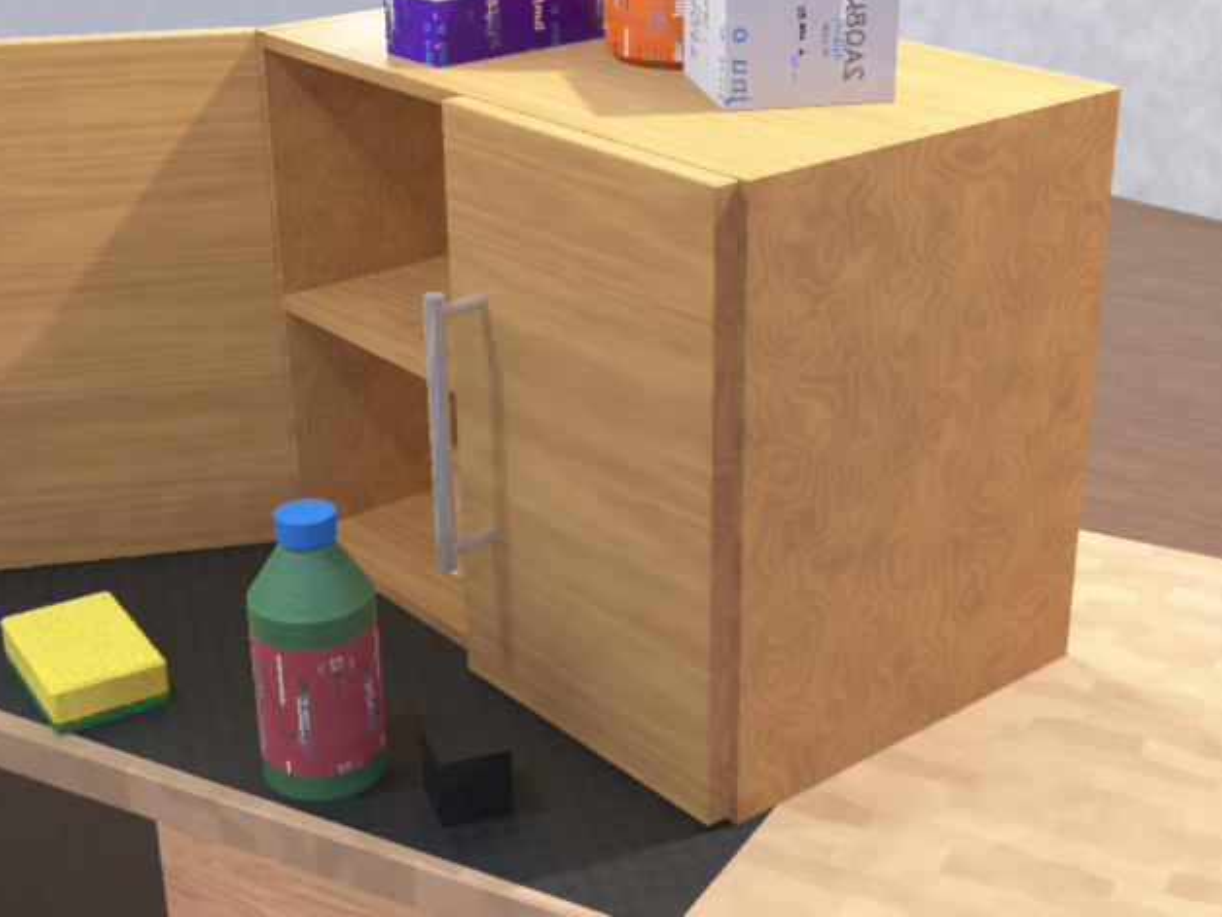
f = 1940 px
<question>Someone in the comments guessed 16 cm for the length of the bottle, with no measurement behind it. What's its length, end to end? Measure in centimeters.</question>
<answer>15.5</answer>
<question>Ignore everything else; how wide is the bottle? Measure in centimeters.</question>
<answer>6.2</answer>
